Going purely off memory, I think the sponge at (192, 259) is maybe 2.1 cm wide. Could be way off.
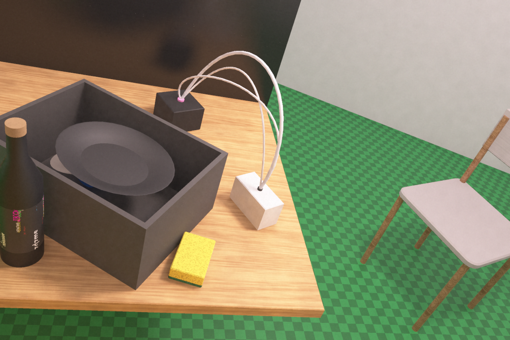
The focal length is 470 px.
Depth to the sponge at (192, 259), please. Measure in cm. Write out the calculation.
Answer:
Actual span ≈ 7.0 cm
Opposite edges: (175, 254), (208, 264)
Apparent span = √((208 − 175)² + (264 − 254)²) = 34 px
Distance = focal length × actual span / apparent span = 470 × 7.0 / 34 = 96.8 cm
